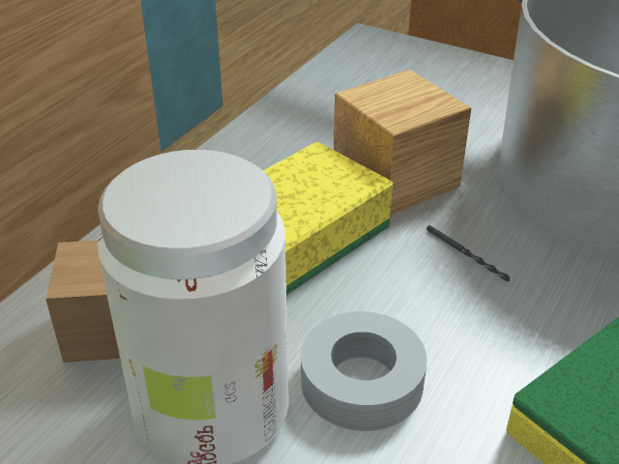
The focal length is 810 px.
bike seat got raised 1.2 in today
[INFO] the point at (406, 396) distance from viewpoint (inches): 14.8
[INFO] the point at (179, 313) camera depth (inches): 11.8
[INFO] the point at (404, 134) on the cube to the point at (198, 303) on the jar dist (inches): 8.8
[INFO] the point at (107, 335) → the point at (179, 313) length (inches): 4.8
